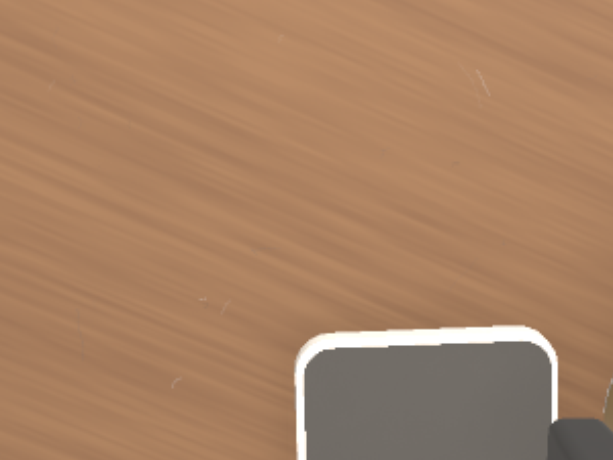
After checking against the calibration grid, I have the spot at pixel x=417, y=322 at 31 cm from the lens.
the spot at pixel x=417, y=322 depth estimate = 31 cm
